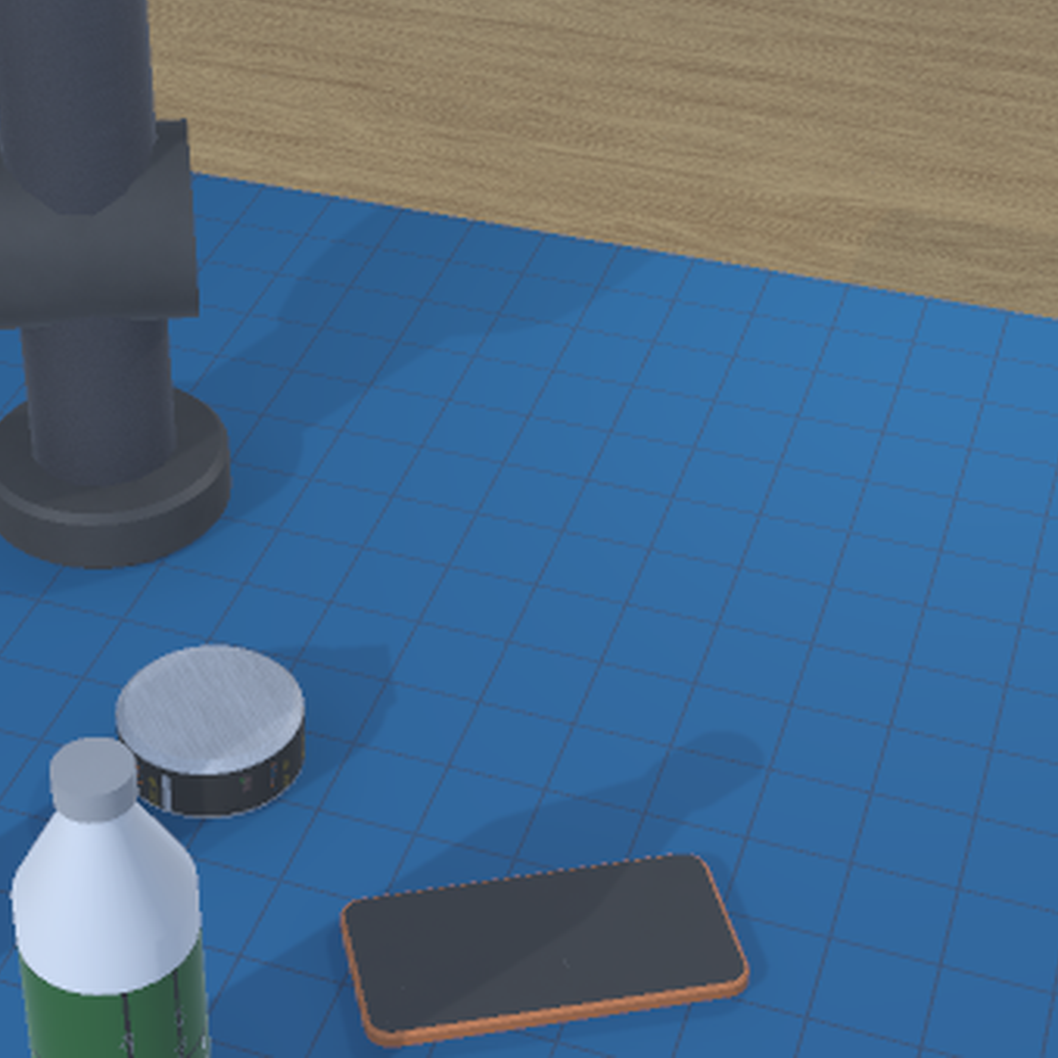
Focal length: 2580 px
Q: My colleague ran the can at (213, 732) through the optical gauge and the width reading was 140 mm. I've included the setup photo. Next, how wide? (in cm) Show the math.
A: Actual size ≈ 14.0 cm (from the question)
No estimate is needed, so the answer is 14.0 cm.
